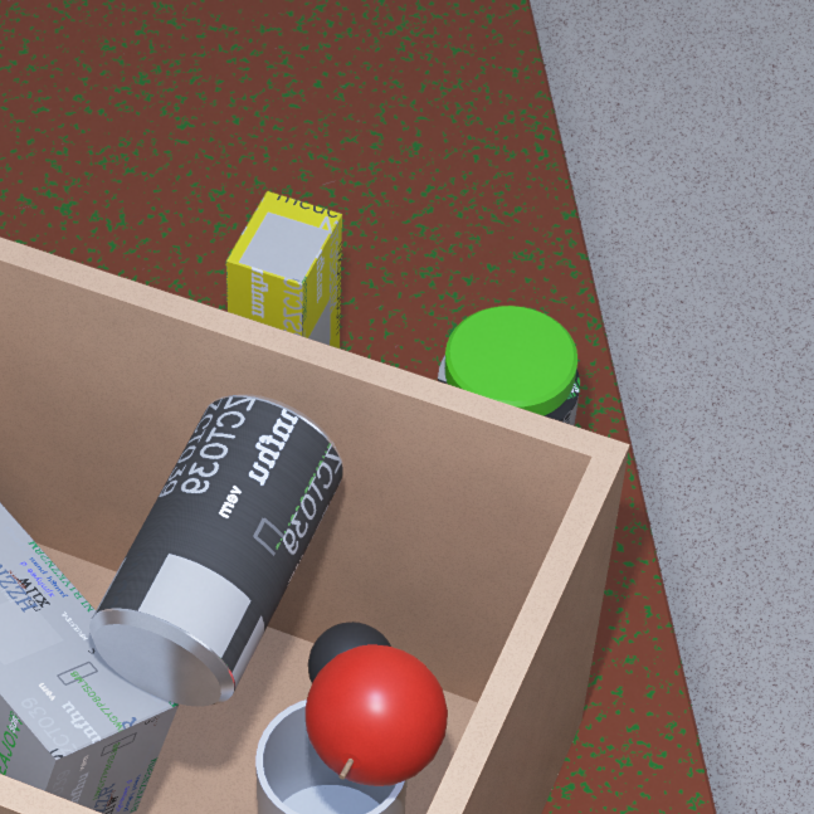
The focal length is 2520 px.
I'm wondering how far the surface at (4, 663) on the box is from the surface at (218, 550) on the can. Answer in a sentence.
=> The segment joining the surface at (218, 550) on the can and the surface at (4, 663) on the box has a length of 4 in.
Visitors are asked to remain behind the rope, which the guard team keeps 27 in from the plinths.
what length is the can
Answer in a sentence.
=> The true length of the can, not its pixel size, is 5 in.
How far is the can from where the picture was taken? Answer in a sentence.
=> The distance from the camera to the can is 40 in.
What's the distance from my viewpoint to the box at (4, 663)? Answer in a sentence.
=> The camera sees the box at (4, 663) at a depth of 42 in.
